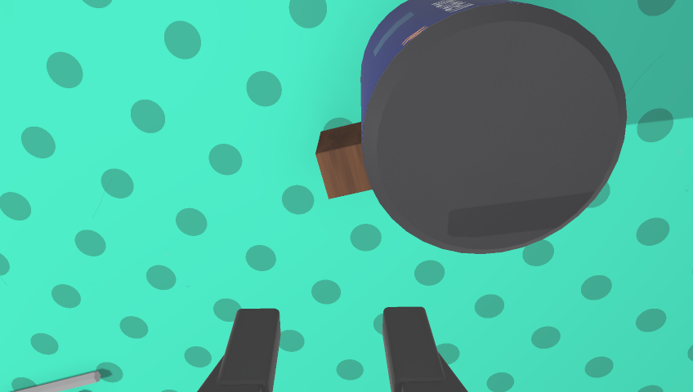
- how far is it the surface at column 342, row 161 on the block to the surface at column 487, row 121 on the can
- That's roughly 9.4 cm.
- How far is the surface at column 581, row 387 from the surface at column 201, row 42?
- It comes to 30.8 cm.
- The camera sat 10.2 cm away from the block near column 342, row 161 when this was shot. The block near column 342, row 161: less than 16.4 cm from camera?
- Yes
